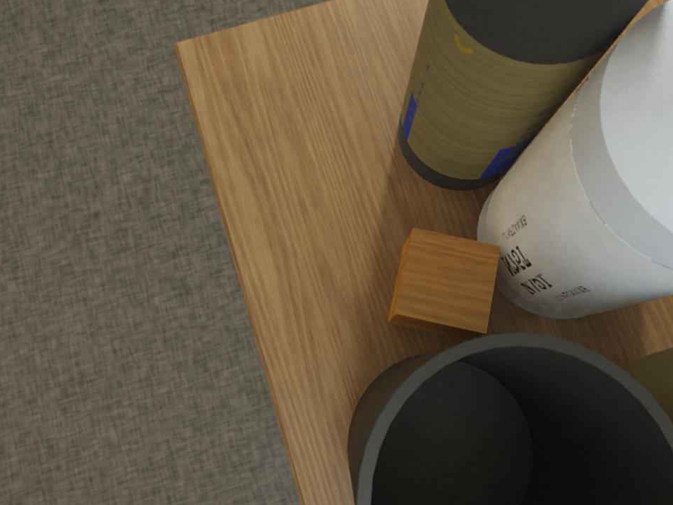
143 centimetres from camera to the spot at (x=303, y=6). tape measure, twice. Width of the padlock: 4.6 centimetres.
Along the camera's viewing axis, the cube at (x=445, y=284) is 26 centimetres out.
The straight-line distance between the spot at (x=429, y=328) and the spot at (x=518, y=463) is 8 centimetres.
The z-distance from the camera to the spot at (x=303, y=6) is 143 centimetres.
